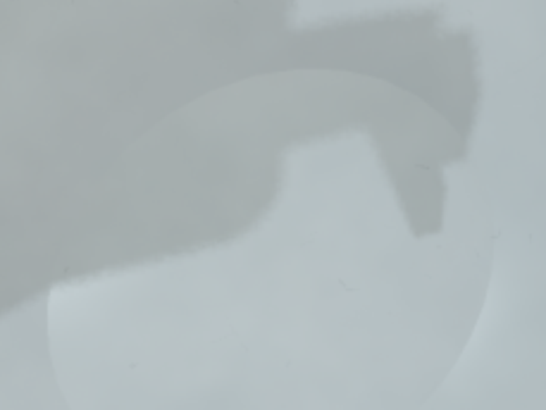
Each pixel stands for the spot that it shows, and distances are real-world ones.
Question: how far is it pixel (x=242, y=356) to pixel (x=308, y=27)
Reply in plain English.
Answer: The distance from pixel (x=242, y=356) to pixel (x=308, y=27) is 81 mm.

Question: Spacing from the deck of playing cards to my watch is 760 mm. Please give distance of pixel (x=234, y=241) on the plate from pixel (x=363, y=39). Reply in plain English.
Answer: Taking depth into account, pixel (x=234, y=241) on the plate and pixel (x=363, y=39) are 53 mm apart.

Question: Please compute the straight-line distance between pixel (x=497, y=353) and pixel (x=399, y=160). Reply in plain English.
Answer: Going straight from pixel (x=497, y=353) to pixel (x=399, y=160) covers 71 mm.

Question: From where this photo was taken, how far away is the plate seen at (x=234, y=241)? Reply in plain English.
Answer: The plate seen at (x=234, y=241) is at a depth of 167 mm.

